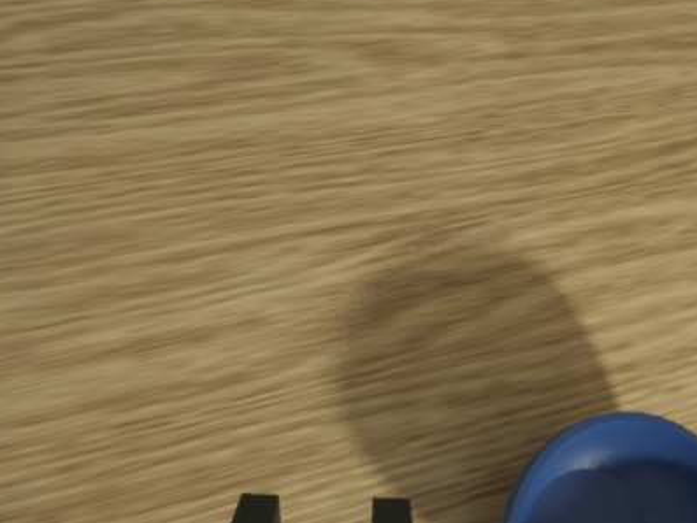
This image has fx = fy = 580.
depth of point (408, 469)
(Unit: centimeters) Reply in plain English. About 22.4cm.
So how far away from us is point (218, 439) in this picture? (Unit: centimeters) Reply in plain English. 21.5cm from the camera.
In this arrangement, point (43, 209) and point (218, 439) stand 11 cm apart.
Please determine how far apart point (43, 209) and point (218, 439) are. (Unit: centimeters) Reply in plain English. Based on your figure, 11cm.
